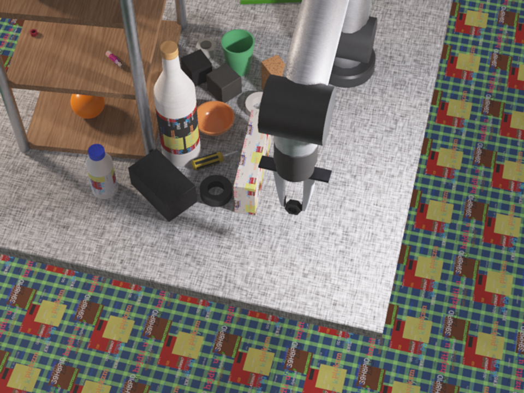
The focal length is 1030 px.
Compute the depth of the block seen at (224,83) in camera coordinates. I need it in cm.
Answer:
approximately 206 centimeters
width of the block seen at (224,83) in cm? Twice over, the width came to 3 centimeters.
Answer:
3 centimeters
